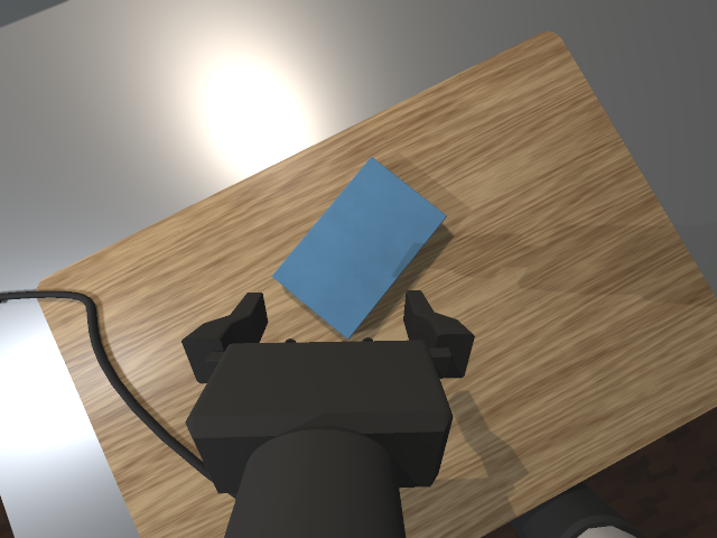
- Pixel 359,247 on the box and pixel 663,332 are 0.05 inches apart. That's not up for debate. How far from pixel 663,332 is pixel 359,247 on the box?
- About 12 inches, going by the photo. Is 0.05 inches a typo?
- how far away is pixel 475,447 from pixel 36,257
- 18.1 inches
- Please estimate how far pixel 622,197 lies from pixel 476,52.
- 8.2 inches
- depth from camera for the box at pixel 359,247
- 9.6 inches
